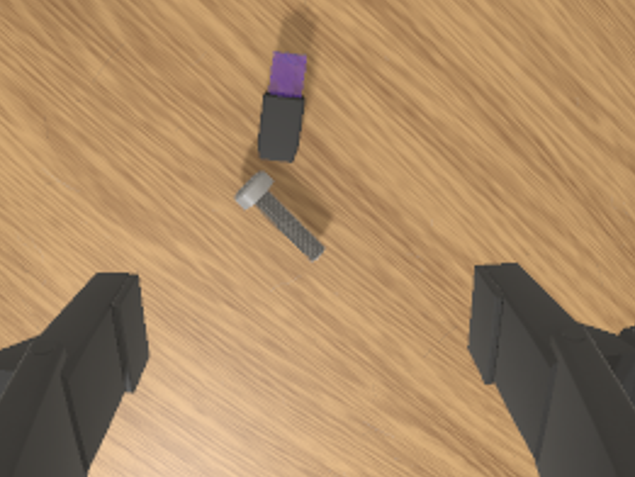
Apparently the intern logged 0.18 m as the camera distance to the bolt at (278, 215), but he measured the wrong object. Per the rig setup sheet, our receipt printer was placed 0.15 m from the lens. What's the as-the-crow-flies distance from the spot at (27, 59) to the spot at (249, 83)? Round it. The segment joining the spot at (27, 59) and the spot at (249, 83) has a length of 0.09 m.
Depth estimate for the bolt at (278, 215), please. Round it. In camera coordinates, the bolt at (278, 215) has a depth of 0.23 m.
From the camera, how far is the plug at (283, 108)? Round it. The plug at (283, 108) has a depth from the camera of 0.21 m.
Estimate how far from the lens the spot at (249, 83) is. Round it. The z-distance from the camera to the spot at (249, 83) is 0.22 m.
